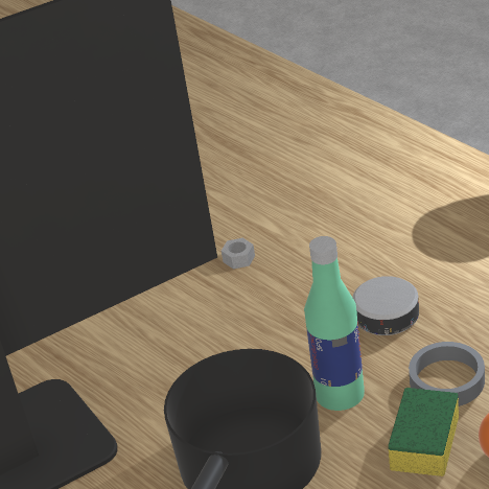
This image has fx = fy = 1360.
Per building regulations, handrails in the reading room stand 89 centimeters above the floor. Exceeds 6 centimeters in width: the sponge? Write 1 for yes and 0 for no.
1

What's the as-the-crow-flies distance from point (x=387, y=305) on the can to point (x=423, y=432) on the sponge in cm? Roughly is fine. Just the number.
24

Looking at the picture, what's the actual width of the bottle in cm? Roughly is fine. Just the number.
6

